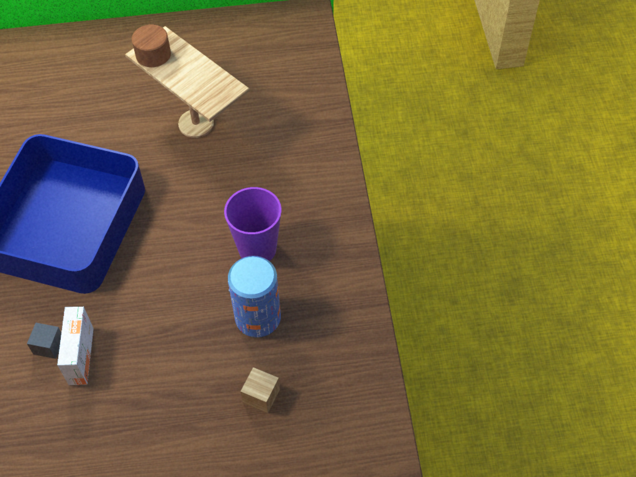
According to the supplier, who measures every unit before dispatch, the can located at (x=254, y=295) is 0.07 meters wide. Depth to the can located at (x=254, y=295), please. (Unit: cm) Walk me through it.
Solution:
Real size = 7.0 cm, as given
Opposite edges: (231, 299), (278, 294)
Apparent size = √((278 − 231)² + (299 − 294)²) = 47 px
Focal length ≈ 960 px
Depth = focal length × real size / apparent size = 960 × 7.0 / 47 = 143.0 cm
